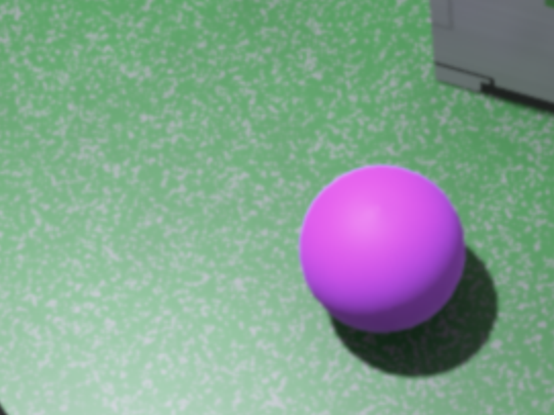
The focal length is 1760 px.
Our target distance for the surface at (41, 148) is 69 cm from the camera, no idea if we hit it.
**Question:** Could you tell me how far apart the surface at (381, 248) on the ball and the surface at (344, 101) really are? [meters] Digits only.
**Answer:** 0.081

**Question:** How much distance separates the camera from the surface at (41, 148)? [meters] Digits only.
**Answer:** 0.506

